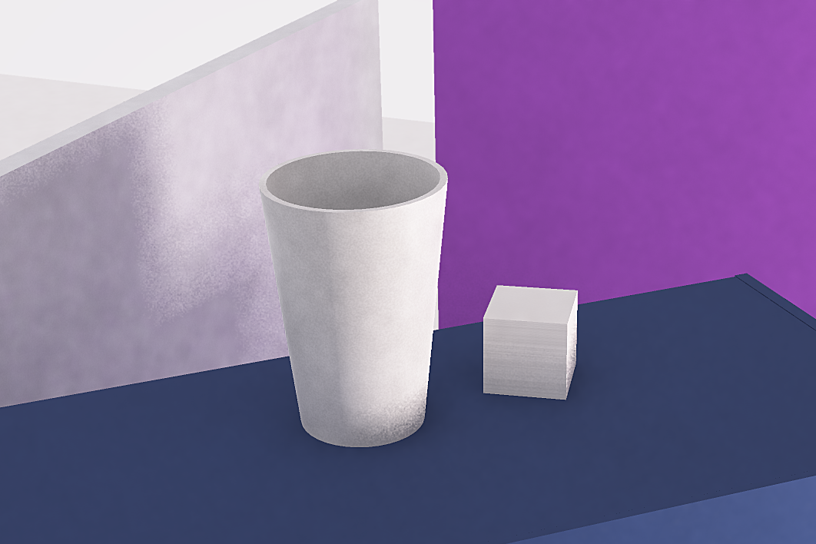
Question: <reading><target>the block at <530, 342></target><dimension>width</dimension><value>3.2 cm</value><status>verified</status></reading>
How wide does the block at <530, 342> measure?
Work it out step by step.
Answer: Actual span ≈ 3.2 cm (from the question)
So the width is 3.2 cm.
